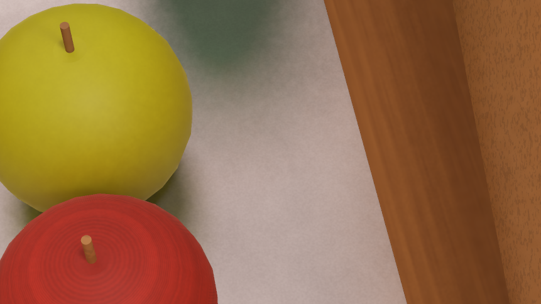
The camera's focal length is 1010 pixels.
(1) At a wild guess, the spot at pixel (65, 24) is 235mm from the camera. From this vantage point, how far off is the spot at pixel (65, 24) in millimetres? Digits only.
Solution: 266
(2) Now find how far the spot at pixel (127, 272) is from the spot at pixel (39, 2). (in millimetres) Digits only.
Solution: 152
